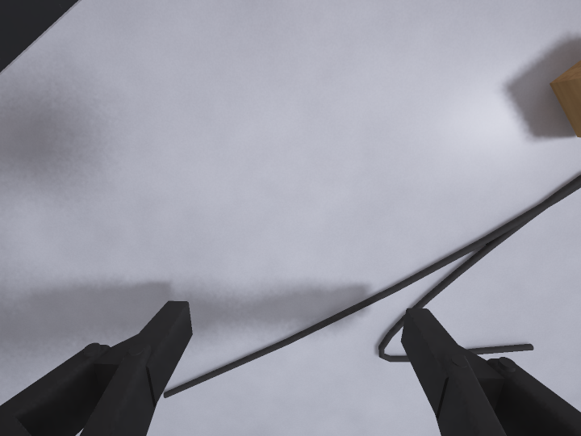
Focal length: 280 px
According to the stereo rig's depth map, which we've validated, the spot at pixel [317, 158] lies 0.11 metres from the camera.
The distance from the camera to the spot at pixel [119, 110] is 0.1 metres.
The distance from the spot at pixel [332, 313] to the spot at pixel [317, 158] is 0.07 metres.
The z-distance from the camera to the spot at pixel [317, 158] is 0.11 metres.
